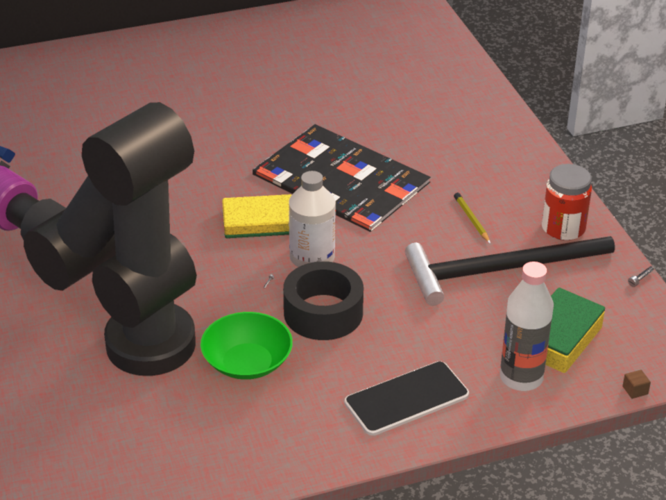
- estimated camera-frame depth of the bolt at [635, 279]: 211 cm.
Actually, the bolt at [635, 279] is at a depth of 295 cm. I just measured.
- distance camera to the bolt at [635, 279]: 295 cm.
